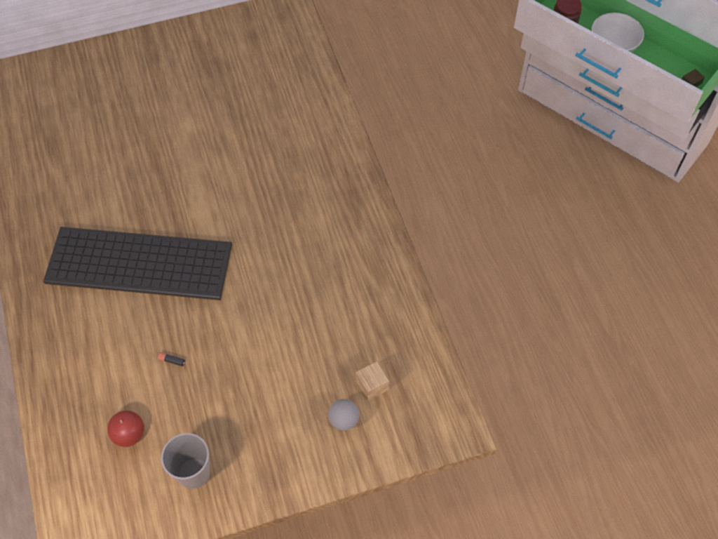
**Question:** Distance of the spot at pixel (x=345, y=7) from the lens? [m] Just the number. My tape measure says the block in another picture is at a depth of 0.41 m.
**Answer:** 3.37

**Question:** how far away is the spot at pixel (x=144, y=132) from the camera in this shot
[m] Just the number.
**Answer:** 2.07

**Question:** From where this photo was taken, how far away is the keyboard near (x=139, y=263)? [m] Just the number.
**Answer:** 1.88

